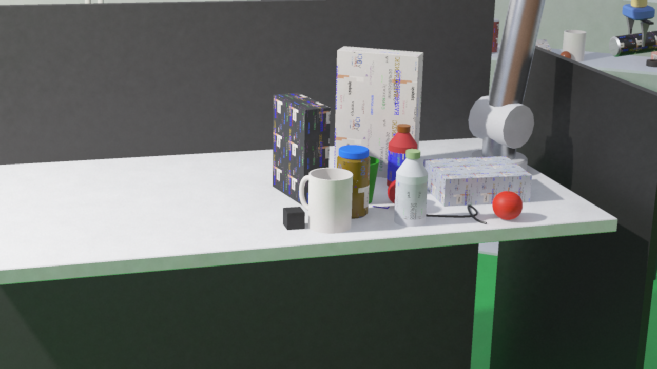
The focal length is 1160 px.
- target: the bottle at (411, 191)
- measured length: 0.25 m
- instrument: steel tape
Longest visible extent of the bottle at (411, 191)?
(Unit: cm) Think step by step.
Real size = 25.0 cm (your figure)
Answer: 25.0 cm
